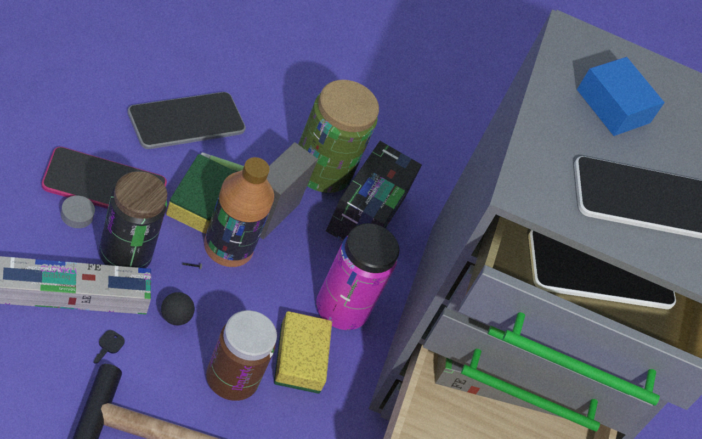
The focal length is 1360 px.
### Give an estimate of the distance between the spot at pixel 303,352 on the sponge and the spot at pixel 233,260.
0.16 m

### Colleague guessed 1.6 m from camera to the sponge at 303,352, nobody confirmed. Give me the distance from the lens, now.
1.63 m

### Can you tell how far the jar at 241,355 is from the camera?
1.52 m

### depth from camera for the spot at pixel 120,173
1.74 m

